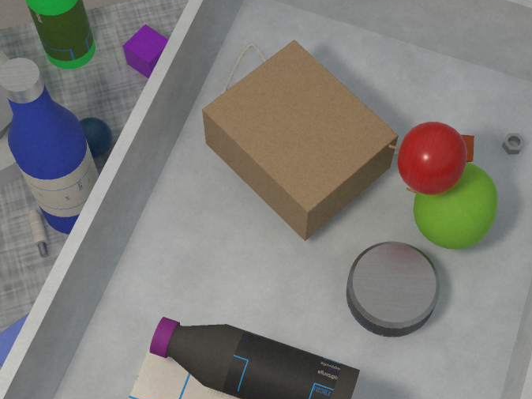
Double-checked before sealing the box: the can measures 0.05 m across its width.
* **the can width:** 0.05 m
